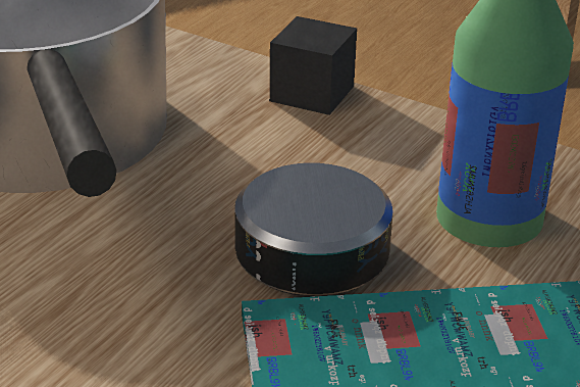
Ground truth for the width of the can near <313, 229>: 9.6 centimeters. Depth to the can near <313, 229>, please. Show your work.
Physical size ~ 9.6 cm (your figure)
Edge pixels: (234, 229), (390, 229)
Size in the image = 390 - 234 = 156 px
Focal length ~ 1200 px
Depth = focal length * physical size / size in the image = 1200 * 9.6 / 156 = 73.8 cm
